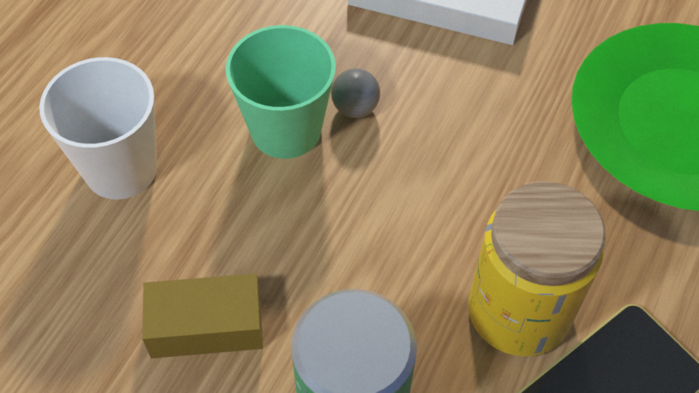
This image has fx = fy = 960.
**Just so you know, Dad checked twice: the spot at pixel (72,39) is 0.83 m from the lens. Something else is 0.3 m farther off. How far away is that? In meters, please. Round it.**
1.13 m

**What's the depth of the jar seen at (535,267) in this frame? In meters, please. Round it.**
0.58 m

